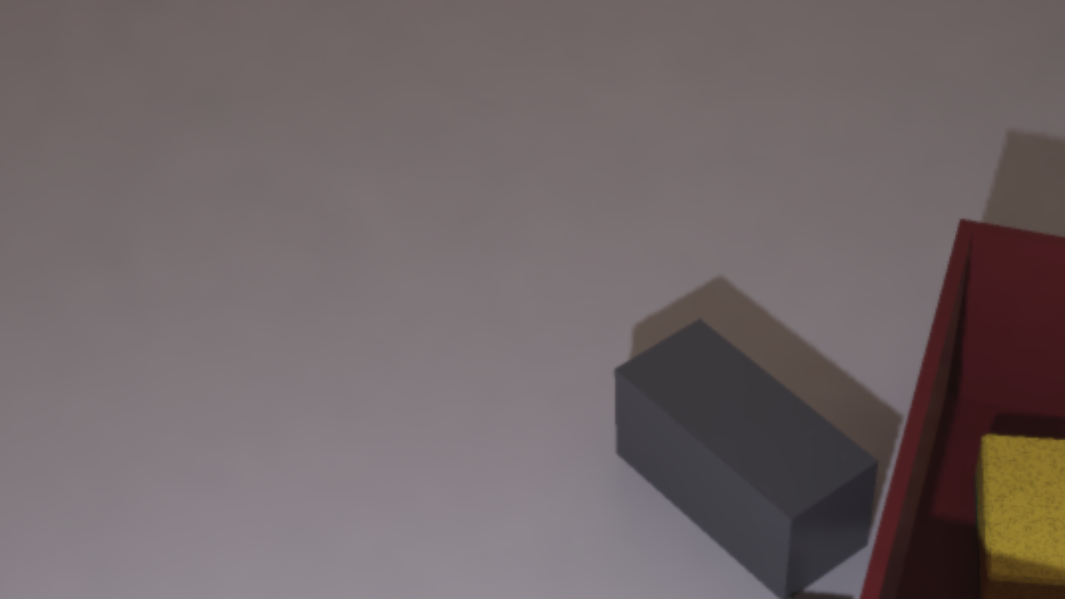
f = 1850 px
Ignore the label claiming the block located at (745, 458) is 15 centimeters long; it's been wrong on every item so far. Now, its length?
14.7 centimeters
